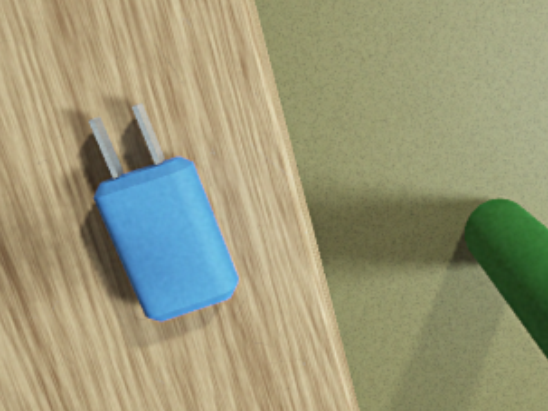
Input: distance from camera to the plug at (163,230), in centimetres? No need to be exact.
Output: 21
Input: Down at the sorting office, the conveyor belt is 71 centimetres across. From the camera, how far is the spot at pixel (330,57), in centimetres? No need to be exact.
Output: 84
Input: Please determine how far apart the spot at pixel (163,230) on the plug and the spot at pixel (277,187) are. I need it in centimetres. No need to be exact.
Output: 4
